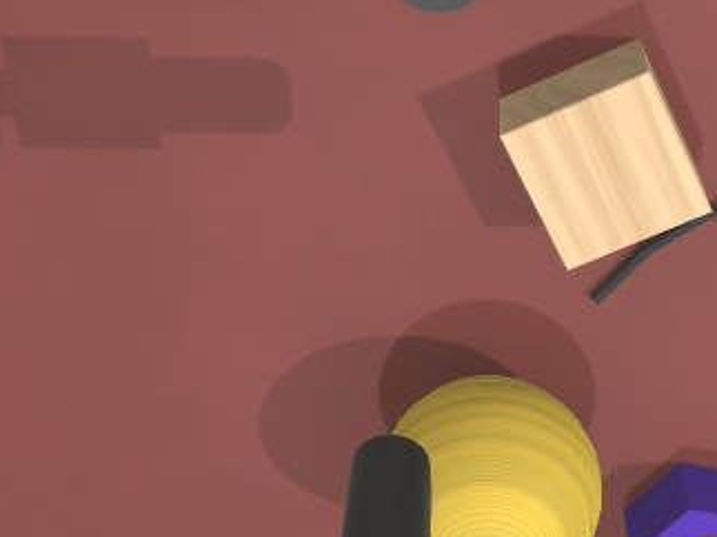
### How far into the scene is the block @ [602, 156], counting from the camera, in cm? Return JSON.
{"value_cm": 28.5}

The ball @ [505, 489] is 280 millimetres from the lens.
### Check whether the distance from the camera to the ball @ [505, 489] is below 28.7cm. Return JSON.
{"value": true}

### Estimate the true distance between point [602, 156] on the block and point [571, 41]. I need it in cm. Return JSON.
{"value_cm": 2.9}

